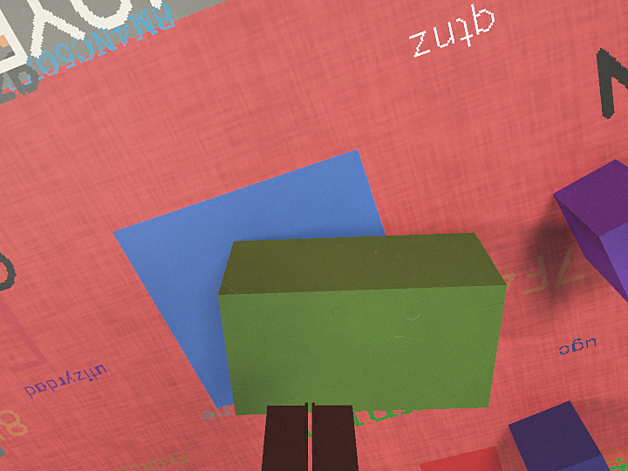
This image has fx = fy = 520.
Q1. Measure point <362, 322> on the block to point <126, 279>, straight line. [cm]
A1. 10.2

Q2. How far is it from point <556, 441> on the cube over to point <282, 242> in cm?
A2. 15.4

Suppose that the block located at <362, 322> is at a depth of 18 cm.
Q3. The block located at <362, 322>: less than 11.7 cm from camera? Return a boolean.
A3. false

